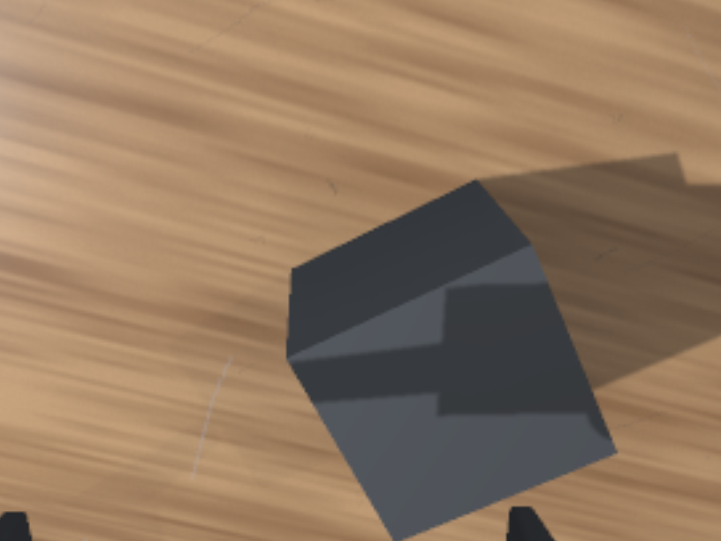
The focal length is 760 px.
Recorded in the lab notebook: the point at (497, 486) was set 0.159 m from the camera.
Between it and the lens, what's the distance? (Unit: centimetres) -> 15.9 centimeters, as you mentioned.
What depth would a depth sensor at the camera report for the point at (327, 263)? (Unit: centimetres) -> The depth is 18.4 centimeters.
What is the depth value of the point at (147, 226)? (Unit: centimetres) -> 18.7 centimeters from the camera.
